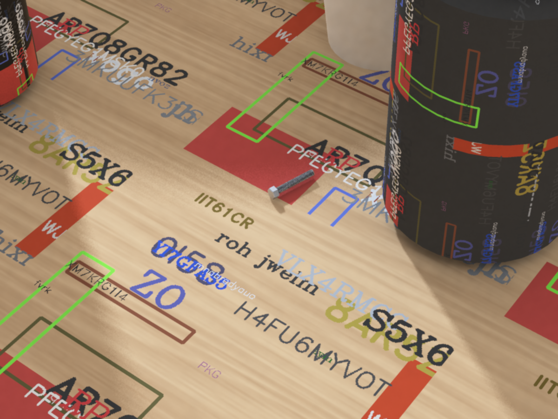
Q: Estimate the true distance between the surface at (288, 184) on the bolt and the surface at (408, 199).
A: The segment joining the surface at (288, 184) on the bolt and the surface at (408, 199) has a length of 2.4 in.
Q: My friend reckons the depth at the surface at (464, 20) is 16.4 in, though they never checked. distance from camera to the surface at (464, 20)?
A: In camera coordinates, the surface at (464, 20) has a depth of 15.5 in.
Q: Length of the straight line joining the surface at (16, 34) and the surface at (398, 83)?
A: The vector from the surface at (16, 34) to the surface at (398, 83) has a length of 7.3 in.
